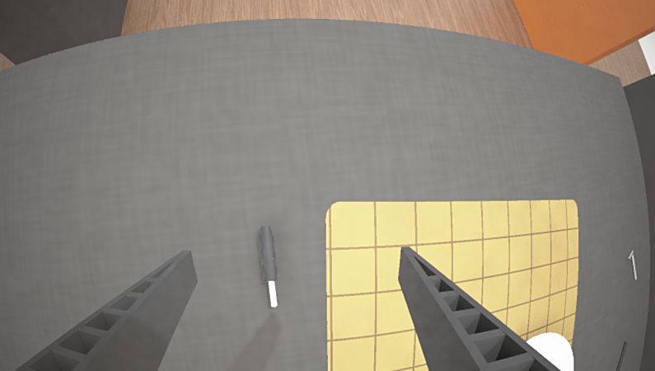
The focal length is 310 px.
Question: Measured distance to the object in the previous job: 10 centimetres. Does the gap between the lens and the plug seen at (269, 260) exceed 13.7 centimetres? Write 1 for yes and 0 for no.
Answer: 1

